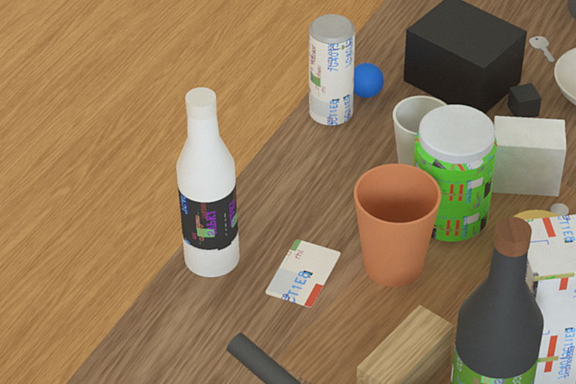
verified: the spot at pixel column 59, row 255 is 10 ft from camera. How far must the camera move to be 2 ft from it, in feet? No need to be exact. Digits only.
8
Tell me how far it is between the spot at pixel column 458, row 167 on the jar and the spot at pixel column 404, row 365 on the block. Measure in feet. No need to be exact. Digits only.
1
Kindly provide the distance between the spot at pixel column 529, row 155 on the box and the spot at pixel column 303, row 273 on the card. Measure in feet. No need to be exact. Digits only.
1
